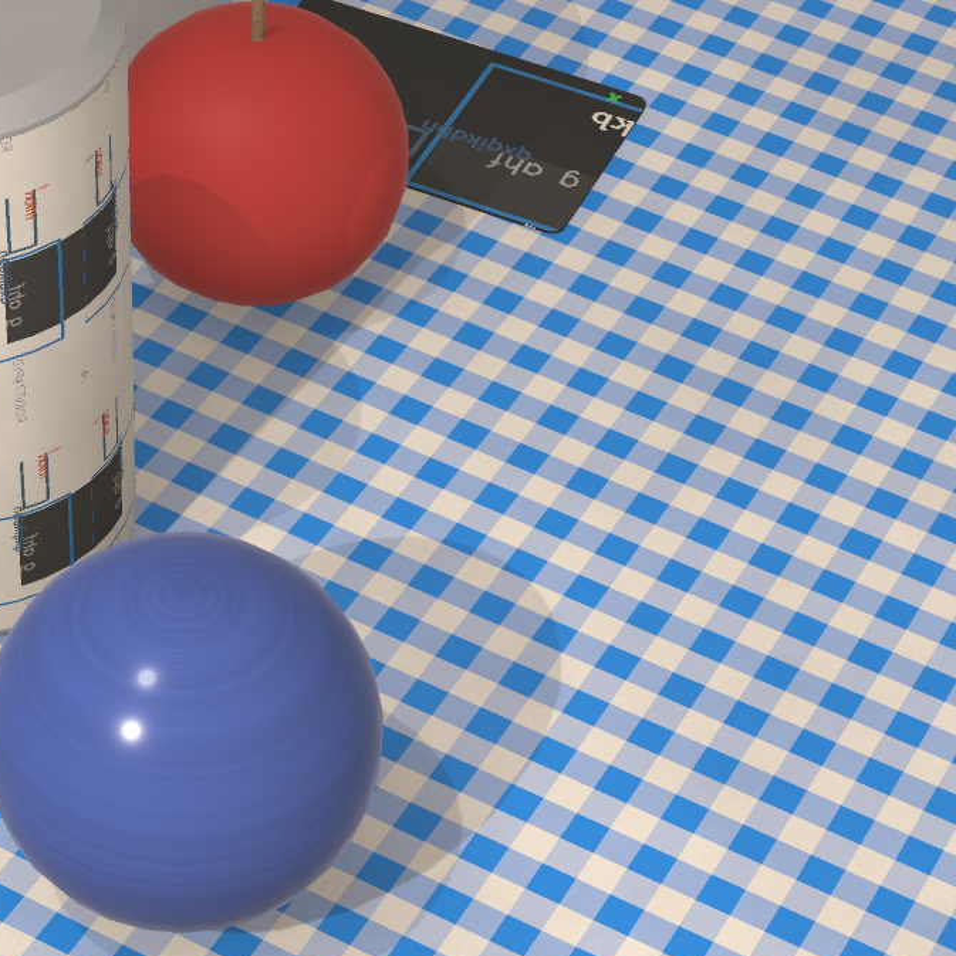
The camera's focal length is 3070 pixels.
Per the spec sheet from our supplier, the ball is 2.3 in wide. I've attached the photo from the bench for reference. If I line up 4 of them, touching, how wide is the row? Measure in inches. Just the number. 9.2
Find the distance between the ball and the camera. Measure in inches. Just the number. 17
